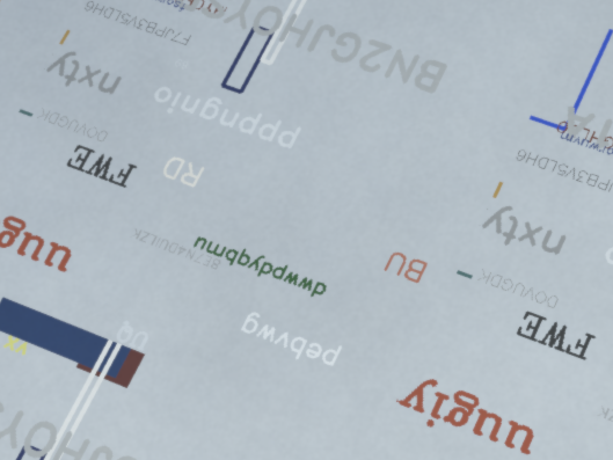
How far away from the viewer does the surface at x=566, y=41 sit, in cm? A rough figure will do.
24 centimeters

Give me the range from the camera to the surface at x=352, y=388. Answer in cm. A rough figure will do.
22 centimeters

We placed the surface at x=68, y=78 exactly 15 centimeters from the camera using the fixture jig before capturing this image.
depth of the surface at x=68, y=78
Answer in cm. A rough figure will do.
15 centimeters

